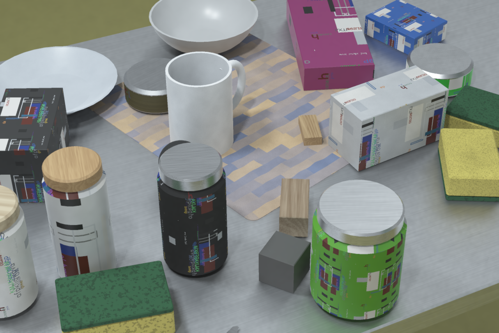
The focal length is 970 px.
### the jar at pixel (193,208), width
roughly 6.5 centimetres

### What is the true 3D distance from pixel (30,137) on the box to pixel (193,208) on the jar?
roughly 23.4 centimetres

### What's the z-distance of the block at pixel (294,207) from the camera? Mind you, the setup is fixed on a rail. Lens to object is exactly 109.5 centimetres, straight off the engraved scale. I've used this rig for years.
109.5 centimetres

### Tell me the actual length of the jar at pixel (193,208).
roughly 14.4 centimetres

